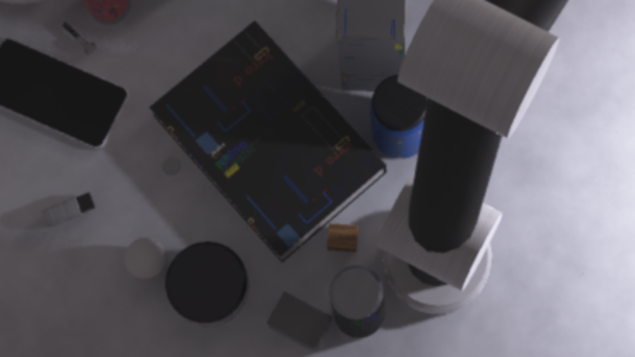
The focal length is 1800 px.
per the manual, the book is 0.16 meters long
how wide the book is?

approximately 0.11 meters

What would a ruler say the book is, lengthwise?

0.16 meters

